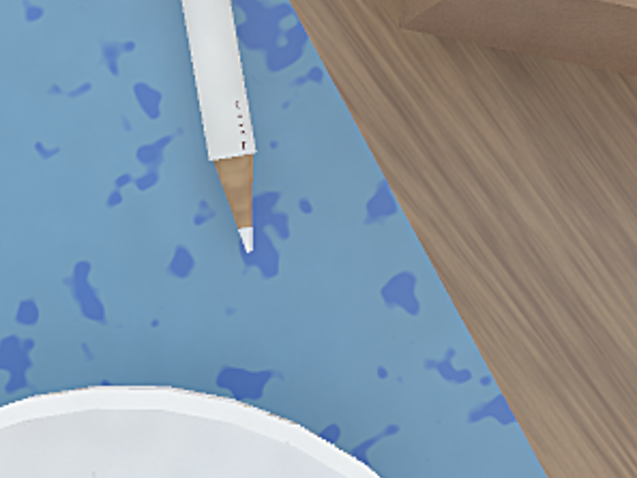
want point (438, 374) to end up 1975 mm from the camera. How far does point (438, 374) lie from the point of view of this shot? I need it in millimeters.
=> 233
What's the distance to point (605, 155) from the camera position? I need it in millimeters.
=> 233
